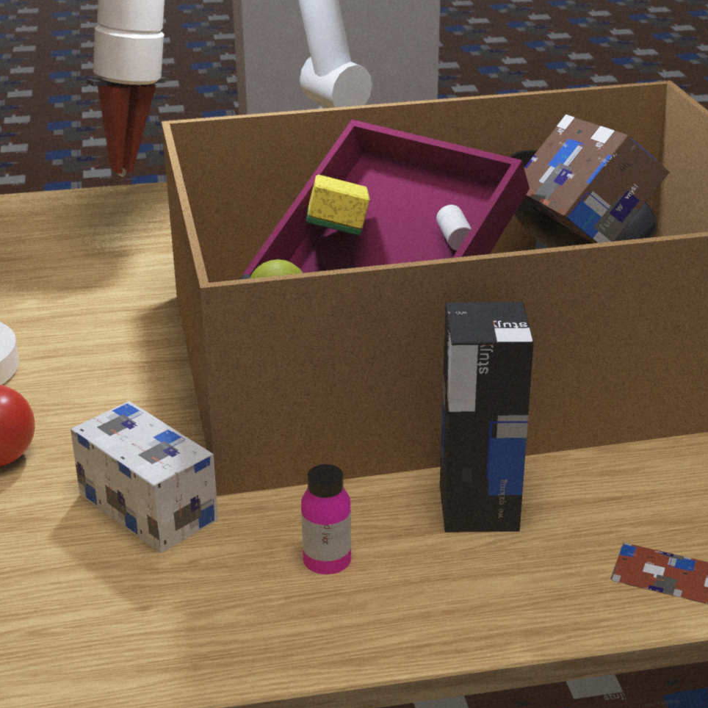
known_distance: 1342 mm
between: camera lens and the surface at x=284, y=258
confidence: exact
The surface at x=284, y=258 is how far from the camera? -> 1342 mm
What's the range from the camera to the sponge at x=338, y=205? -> roughly 1265 mm
